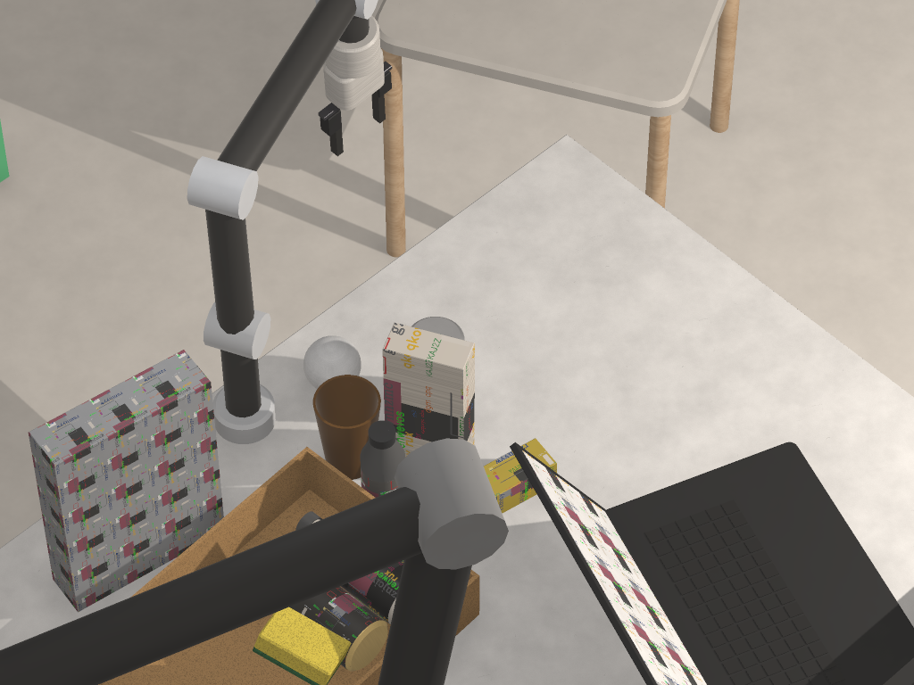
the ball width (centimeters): 6
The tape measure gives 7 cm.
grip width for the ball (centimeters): 7
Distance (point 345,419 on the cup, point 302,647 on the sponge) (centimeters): 38
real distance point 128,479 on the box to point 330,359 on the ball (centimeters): 38
